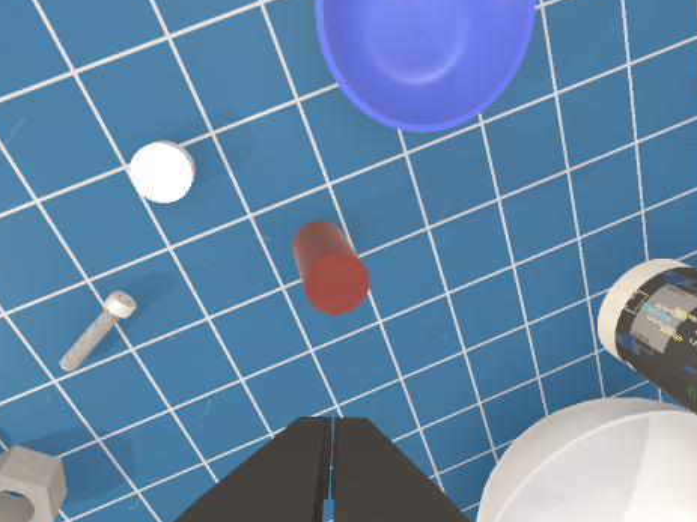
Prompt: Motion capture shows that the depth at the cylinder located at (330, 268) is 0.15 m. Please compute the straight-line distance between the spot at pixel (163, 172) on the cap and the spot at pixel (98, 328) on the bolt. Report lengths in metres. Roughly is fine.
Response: 0.07

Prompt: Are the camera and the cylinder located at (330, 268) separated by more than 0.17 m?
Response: Nope

